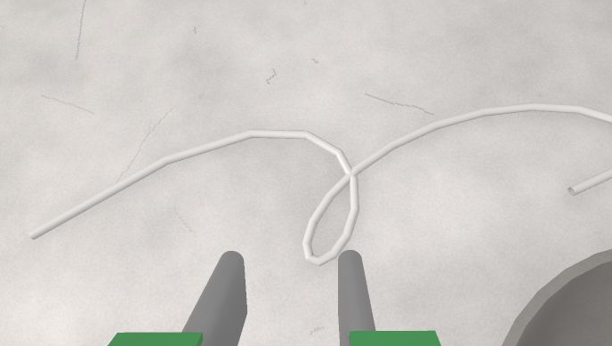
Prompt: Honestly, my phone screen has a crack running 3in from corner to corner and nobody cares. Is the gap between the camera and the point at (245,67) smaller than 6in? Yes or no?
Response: no

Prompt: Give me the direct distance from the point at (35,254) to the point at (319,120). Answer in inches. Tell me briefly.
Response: Close to 5in.

